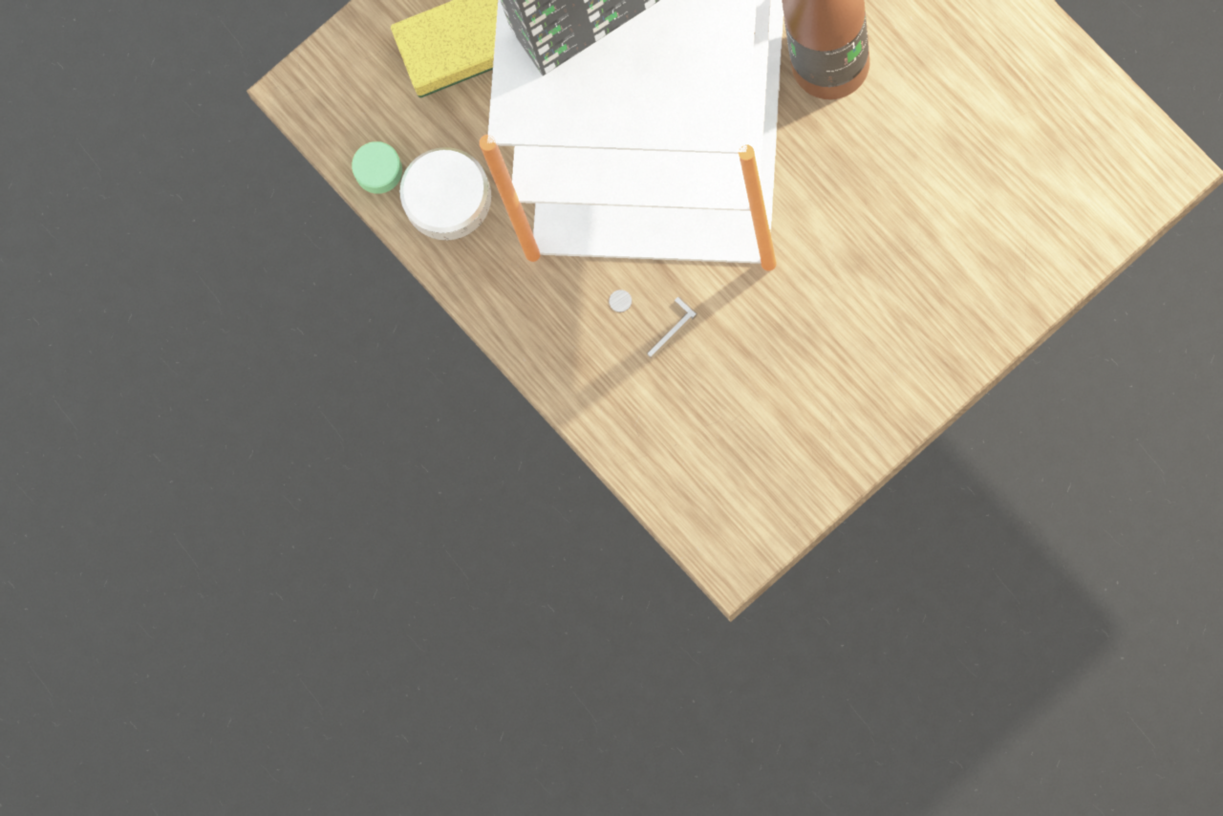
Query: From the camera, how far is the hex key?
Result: Approximately 399 cm.
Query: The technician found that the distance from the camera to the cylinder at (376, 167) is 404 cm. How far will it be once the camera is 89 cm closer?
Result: 315 cm.
